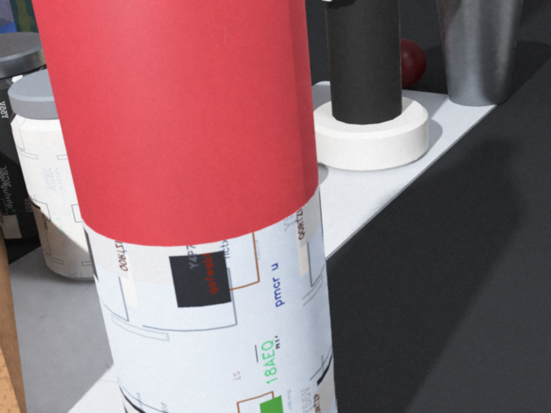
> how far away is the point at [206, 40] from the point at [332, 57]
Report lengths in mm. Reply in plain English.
Just about 434 millimetres.
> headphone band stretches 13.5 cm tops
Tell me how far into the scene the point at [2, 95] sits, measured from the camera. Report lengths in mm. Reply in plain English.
556 millimetres from the camera.
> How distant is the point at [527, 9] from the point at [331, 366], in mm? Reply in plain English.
About 892 millimetres apart.
